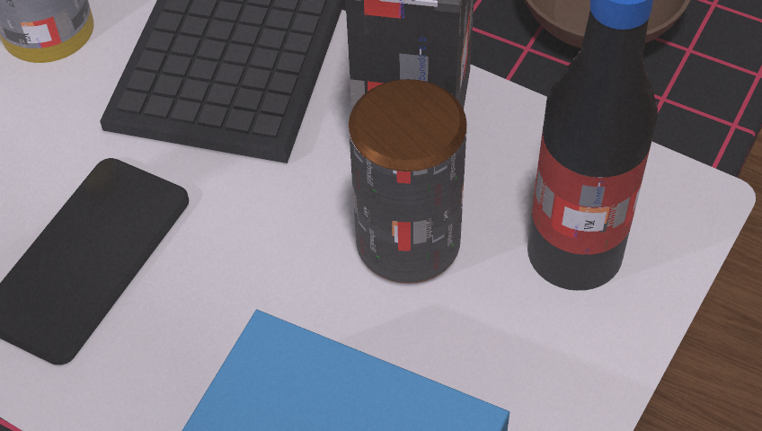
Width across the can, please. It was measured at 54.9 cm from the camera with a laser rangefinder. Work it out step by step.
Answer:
Distance from the camera ≈ 54.9 cm, as given
Edges: (352, 181), (463, 181)
Apparent size = 463 − 352 = 111 px
Focal length ≈ 1280 px
Real size = distance from the camera × apparent size / focal length = 54.9 × 111 / 1280 = 4.8 cm
